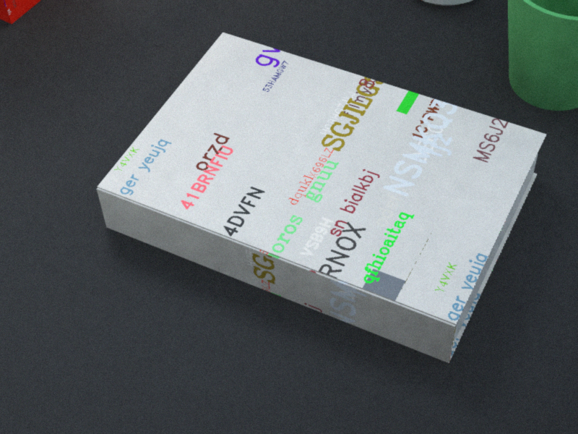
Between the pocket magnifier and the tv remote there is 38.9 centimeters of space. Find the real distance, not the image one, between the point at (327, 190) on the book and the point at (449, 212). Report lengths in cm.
6.7 centimeters

